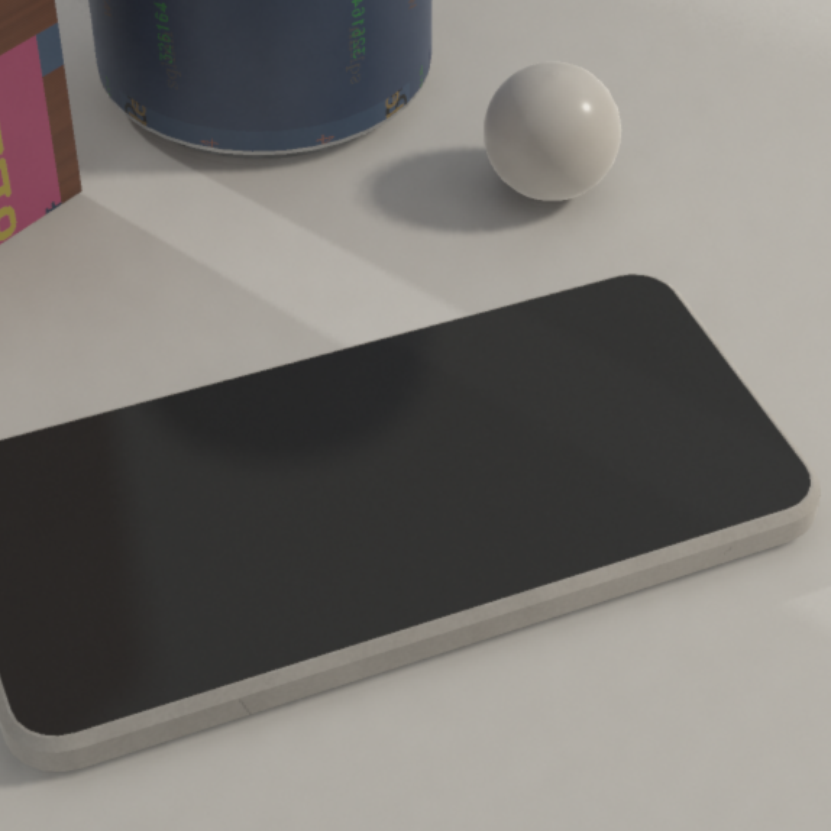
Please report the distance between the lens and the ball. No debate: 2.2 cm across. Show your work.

True span ~ 2.2 cm, as given
Endpoints: (484, 131), (620, 131)
Span in pixels = 620 - 484 = 136 px
Focal length ~ 1980 px
Depth = focal length * true span / span in pixels = 1980 * 2.2 / 136 = 32.0 cm
